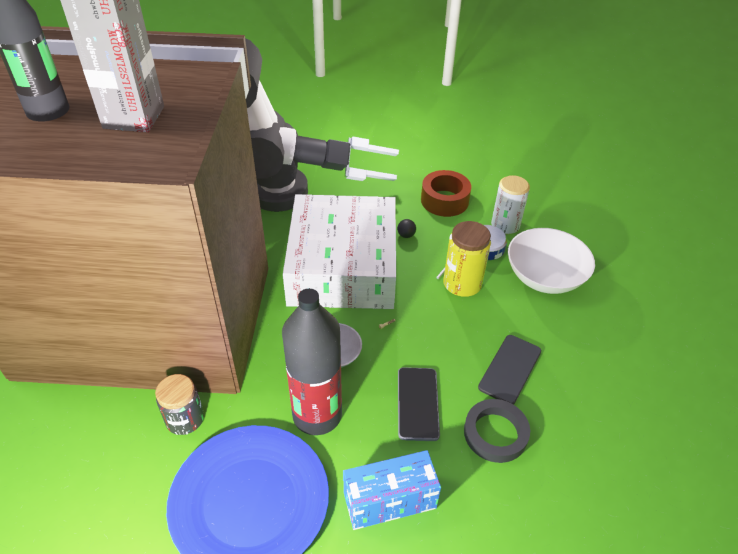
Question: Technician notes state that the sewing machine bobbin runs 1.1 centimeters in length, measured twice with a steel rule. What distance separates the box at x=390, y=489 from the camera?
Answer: 97.1 centimeters

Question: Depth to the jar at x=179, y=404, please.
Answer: 104.9 centimeters

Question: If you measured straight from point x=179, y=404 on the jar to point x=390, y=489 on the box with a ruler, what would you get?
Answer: 36.5 centimeters

